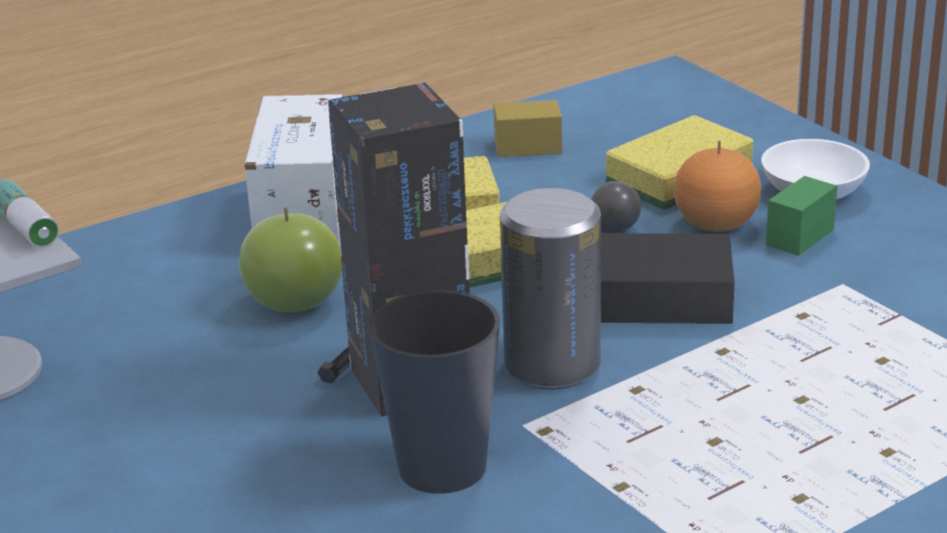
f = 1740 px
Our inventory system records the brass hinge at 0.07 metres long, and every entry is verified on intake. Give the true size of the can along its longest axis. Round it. 0.13 metres.
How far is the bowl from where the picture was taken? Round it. 1.44 metres.
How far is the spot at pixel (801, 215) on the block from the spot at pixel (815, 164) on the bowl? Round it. 0.15 metres.
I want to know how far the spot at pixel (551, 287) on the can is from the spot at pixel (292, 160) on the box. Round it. 0.28 metres.
